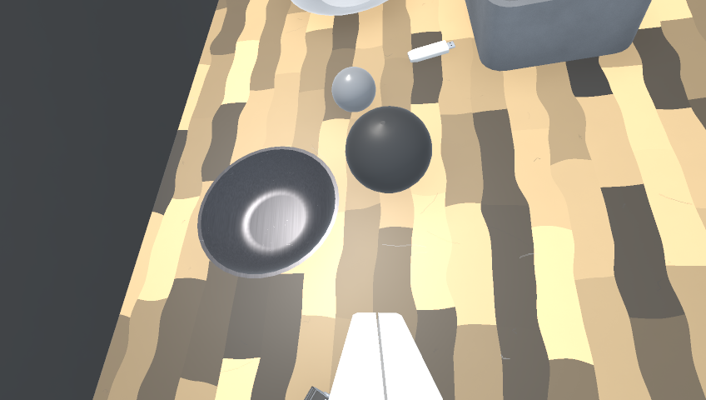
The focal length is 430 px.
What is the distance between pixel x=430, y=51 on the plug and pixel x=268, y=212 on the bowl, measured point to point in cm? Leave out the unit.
21.8
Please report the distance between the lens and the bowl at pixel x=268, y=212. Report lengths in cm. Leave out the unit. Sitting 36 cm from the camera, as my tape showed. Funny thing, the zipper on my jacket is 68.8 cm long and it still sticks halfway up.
36
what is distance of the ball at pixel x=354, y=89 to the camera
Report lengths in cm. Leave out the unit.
36.8
